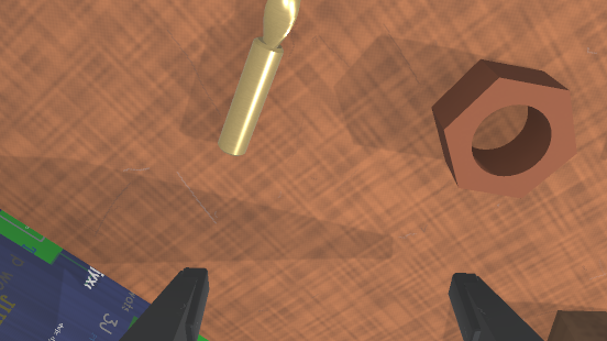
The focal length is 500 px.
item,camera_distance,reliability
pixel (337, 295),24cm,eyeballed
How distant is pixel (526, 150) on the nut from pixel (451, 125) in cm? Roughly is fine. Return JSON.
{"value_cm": 3}
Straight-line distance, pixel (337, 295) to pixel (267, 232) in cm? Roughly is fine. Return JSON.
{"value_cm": 4}
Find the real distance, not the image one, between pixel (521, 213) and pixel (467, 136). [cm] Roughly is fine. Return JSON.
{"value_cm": 5}
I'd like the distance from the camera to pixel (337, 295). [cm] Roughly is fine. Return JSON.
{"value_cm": 18}
